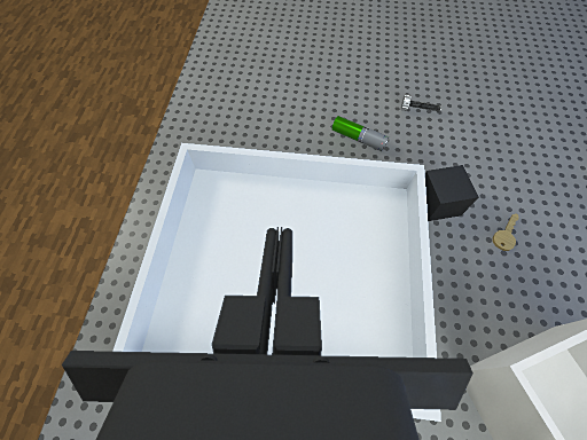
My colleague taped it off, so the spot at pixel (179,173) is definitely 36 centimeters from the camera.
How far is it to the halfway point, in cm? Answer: 18 centimeters
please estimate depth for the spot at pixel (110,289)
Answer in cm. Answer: roughly 34.5 centimeters
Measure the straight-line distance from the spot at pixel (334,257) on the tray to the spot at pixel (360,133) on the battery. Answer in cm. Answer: roughly 15.8 centimeters
